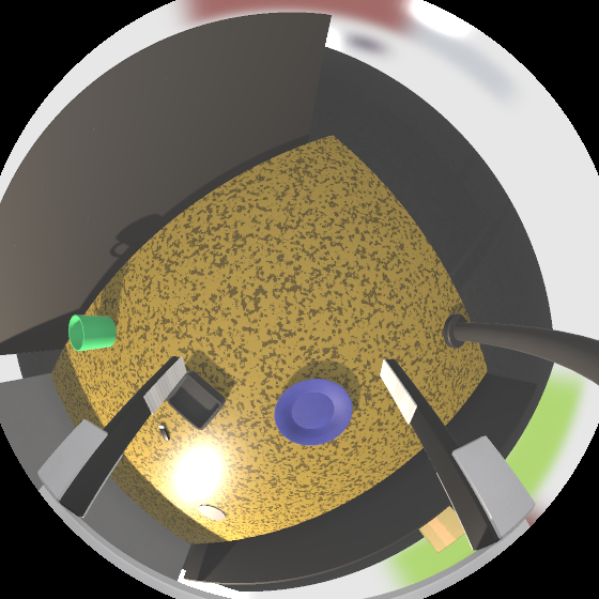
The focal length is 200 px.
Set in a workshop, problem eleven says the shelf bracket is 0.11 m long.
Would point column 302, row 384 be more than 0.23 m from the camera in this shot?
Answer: yes
